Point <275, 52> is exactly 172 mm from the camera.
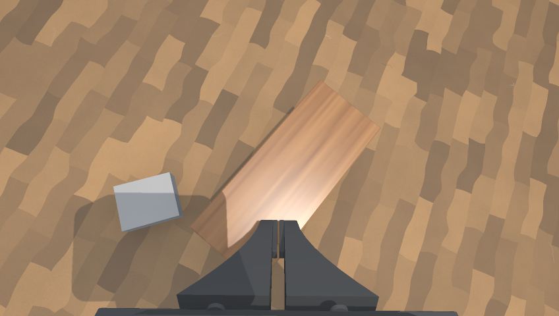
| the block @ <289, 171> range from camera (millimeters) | 116 |
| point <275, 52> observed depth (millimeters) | 172 |
